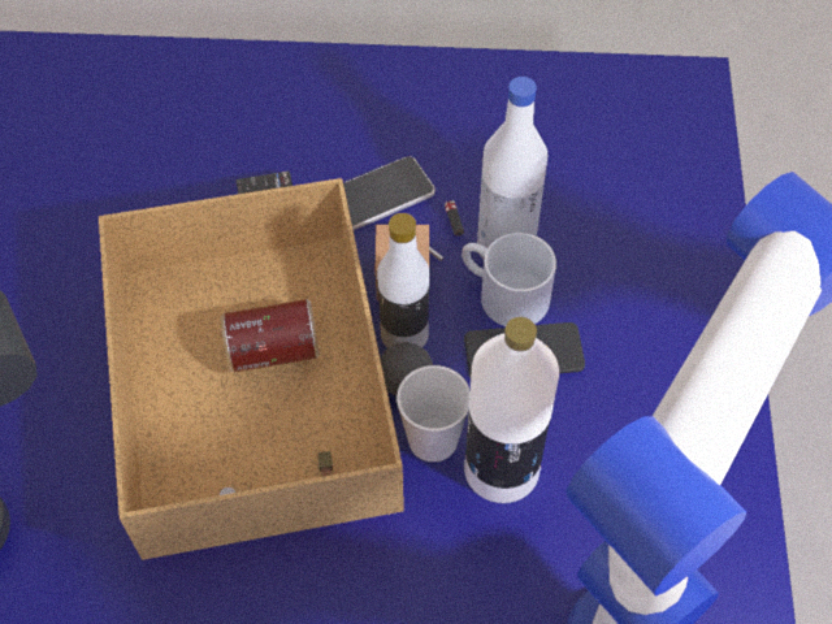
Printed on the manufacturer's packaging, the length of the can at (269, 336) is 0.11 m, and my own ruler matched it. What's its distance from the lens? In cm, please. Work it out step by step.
Physical size ≈ 11.0 cm (your figure)
Endpoints: (224, 343), (315, 328)
Size in pixels = √((315 - 224)² + (343 - 328)²) = 92 px
Focal length ≈ 1190 px
Distance = focal length × physical size / size in pixels = 1190 × 11.0 / 92 = 142.3 cm
